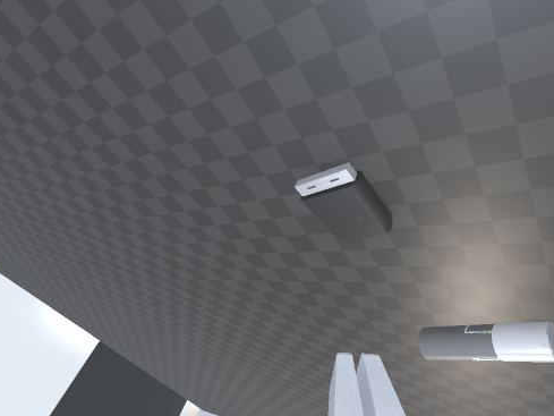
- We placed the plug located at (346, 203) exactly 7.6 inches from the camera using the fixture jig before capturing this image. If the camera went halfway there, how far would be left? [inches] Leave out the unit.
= 3.8
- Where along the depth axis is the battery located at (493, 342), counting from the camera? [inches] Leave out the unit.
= 9
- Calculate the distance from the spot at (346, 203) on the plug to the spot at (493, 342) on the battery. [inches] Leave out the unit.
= 5
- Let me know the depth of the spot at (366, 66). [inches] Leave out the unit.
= 5.9
